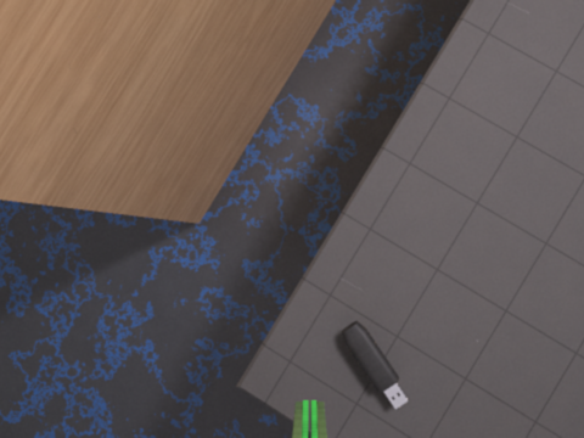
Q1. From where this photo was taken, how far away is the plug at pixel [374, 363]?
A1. Roughly 8.9 in.

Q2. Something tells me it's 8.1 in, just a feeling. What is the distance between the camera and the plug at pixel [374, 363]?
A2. Its depth is about 8.9 in.

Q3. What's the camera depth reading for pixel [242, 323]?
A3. Around 33.8 in.

